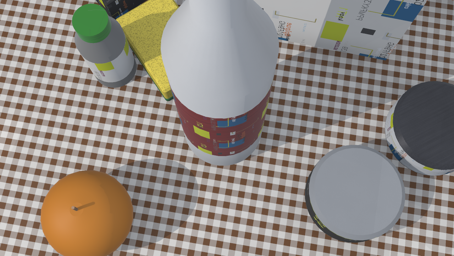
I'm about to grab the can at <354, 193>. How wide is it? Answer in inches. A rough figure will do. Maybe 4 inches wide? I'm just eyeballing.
3
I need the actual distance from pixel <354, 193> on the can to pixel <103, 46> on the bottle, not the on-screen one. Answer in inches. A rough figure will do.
10
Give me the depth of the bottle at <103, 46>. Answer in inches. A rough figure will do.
18
